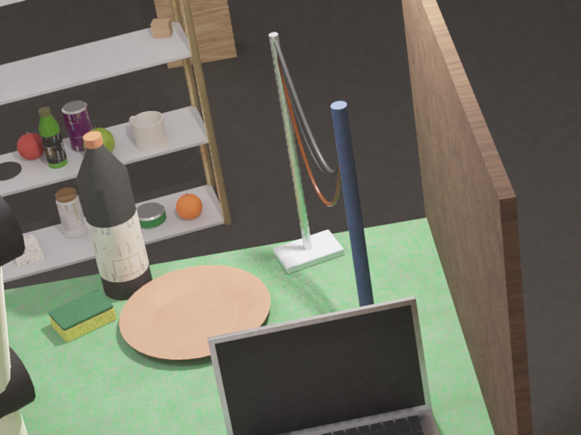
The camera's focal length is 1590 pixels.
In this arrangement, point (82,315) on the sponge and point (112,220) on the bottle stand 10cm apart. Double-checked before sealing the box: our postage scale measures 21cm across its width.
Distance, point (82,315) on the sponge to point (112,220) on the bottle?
10cm

